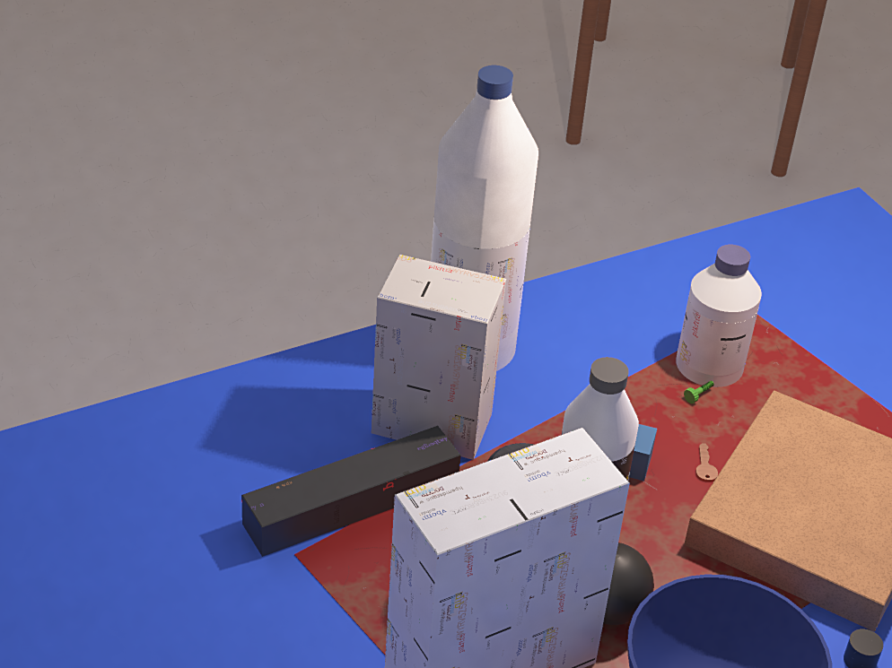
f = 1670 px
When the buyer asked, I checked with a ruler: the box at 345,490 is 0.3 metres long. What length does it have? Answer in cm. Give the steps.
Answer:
Real size = 30.0 cm (from the question)
There's nothing to calculate: the length is 30.0 cm.
